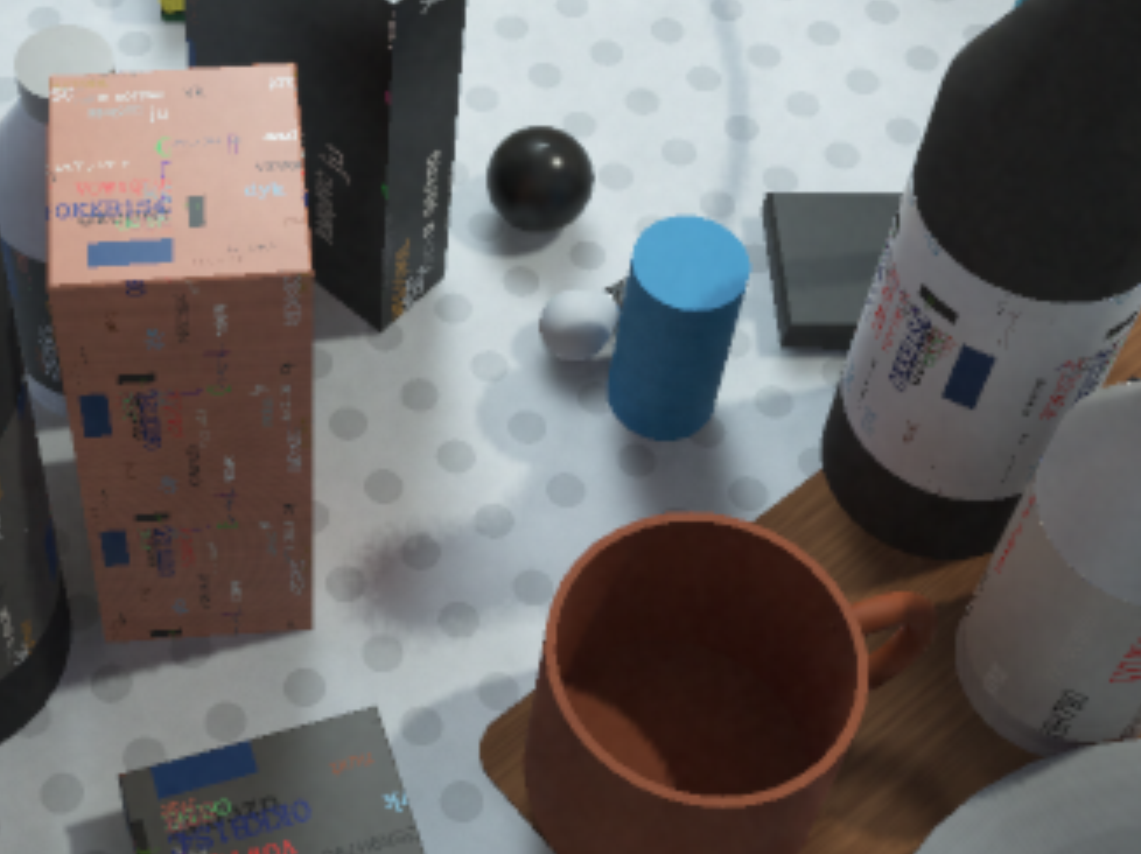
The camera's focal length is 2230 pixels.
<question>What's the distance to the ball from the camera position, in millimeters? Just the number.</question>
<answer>802</answer>
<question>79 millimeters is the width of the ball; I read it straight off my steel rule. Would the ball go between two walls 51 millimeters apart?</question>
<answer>no</answer>
